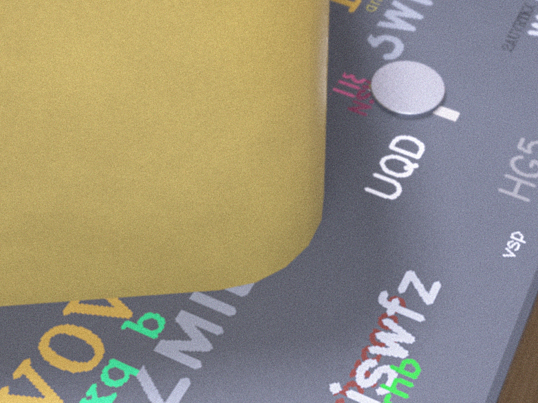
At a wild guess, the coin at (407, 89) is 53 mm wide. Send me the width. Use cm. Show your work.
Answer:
Distance from the camera ≈ 24.1 cm
Edge pixels: (370, 89), (444, 89)
Apparent span = 444 - 370 = 74 px
Focal length ≈ 920 px
Real span = distance from the camera × apparent span / focal length = 24.1 × 74 / 920 = 1.9 cm
